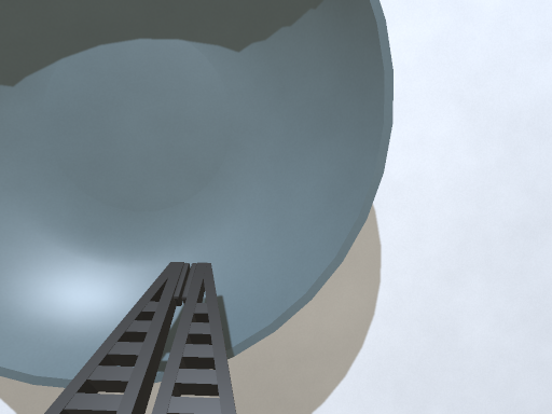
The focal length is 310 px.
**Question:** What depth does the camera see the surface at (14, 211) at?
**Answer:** 4.9 inches.

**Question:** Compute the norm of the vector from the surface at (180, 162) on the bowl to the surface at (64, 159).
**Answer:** 1.9 inches.

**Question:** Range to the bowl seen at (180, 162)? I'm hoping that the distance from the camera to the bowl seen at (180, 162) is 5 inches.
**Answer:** 5.2 inches.

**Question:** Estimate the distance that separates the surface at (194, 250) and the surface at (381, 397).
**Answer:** 4.5 inches.

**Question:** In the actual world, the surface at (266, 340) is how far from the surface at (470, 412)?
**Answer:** 4.3 inches.

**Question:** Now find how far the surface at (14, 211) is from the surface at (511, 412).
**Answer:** 9.7 inches.

